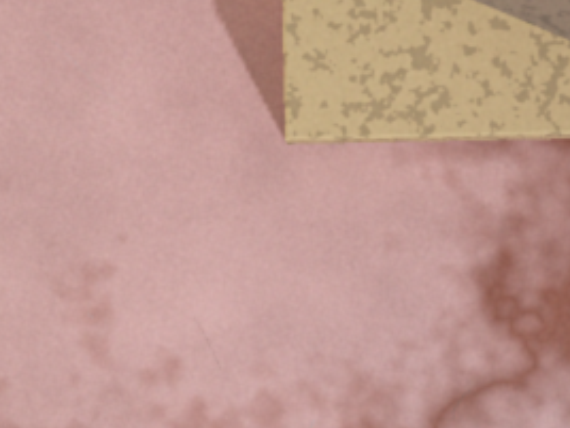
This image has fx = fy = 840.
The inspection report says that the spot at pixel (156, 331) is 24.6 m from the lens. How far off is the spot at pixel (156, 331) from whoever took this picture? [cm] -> It looks closer to 24.6 centimeters, so I'd double-check that 24.6 m.
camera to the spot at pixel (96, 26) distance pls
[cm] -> Approx. 24.1 centimeters.
